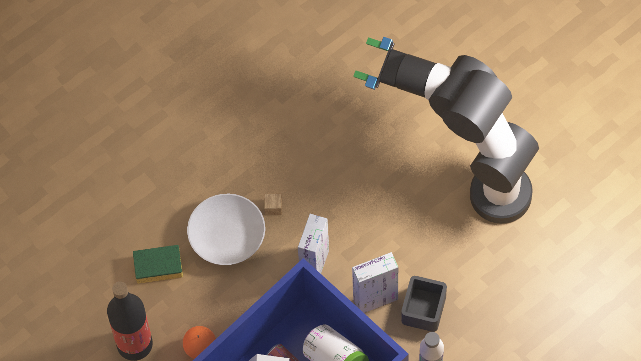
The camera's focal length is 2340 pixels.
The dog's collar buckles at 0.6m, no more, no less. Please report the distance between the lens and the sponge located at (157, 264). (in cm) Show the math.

True size ~ 9.8 cm
Opposite edges: (134, 267), (180, 260)
Size in pixels = sqrt((180 - 134)**2 + (267 - 260)**2) = 47 px
Distance = focal length * true size / size in pixels = 2340 * 9.8 / 47 = 487.9 cm
